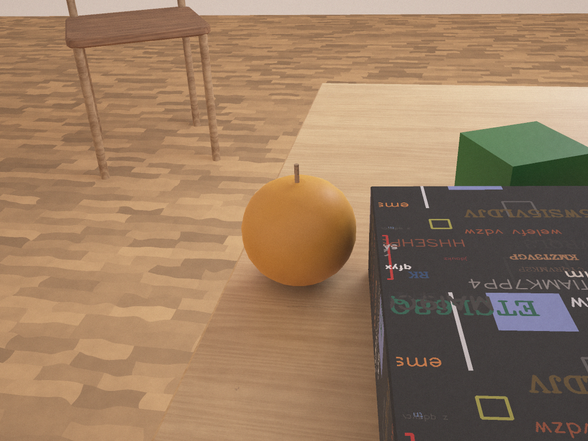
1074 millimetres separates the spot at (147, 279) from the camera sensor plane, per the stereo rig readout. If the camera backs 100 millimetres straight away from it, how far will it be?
1174 millimetres

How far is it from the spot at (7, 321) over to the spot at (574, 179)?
about 965 millimetres

